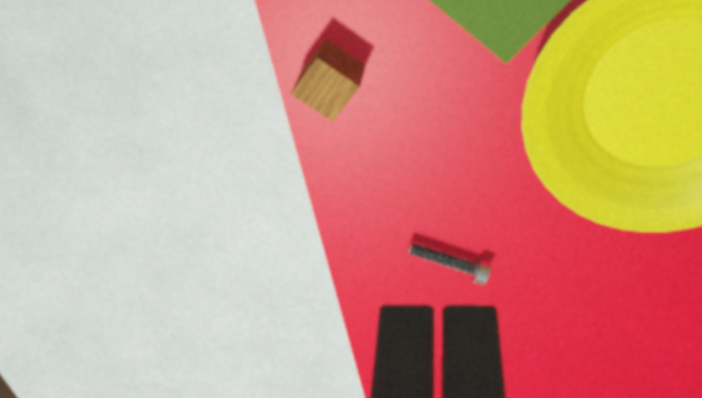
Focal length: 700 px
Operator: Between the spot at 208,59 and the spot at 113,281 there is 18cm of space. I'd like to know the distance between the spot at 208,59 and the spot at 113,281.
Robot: 18cm
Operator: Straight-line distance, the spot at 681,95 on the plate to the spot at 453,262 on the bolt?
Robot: 16cm
